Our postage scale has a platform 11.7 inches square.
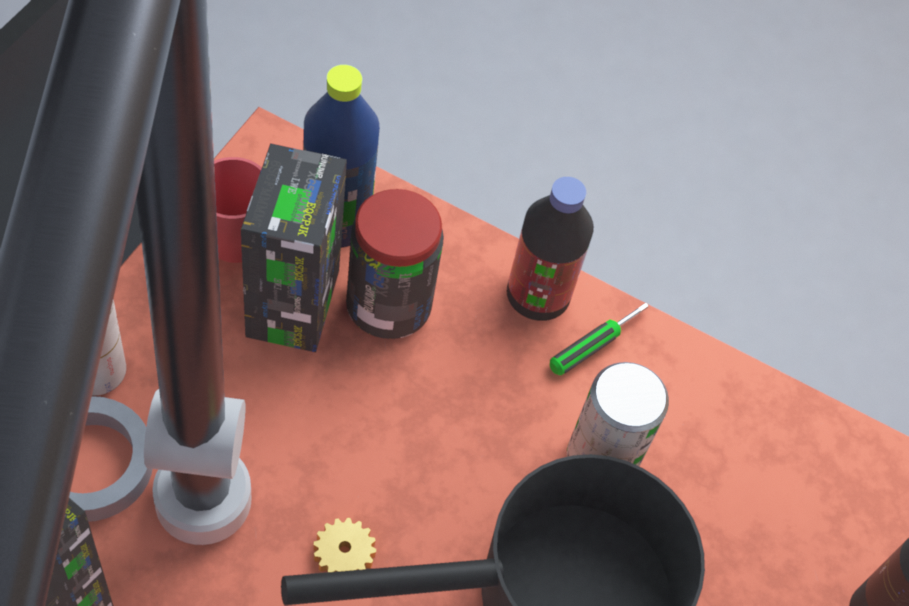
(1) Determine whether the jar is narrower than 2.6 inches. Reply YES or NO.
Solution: NO
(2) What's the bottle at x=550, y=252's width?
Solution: 2.4 inches
